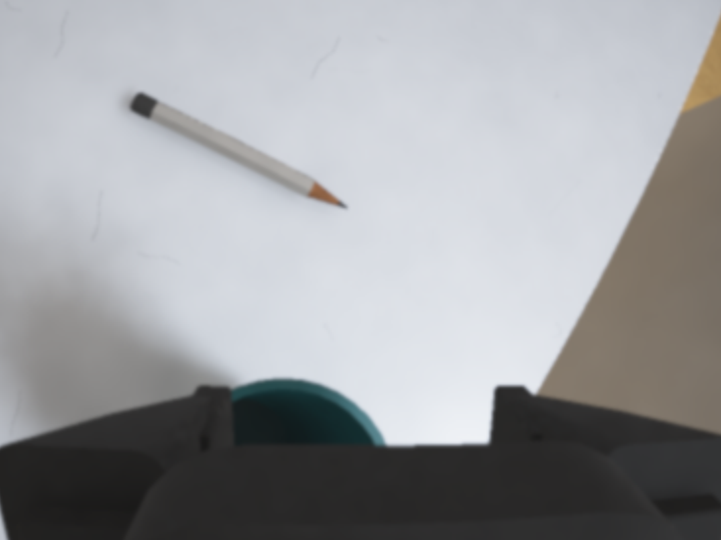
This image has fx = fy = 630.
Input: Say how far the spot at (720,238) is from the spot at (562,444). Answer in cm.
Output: Just about 85.3 cm.
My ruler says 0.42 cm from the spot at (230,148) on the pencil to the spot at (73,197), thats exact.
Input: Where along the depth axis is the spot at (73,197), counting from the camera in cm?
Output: Close to 25.6 cm.
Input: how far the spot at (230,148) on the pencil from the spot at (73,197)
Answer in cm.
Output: Roughly 7.3 cm. The 0.42 cm figure must have the wrong number or unit.
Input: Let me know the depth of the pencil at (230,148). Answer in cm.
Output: I'd estimate 27 cm.
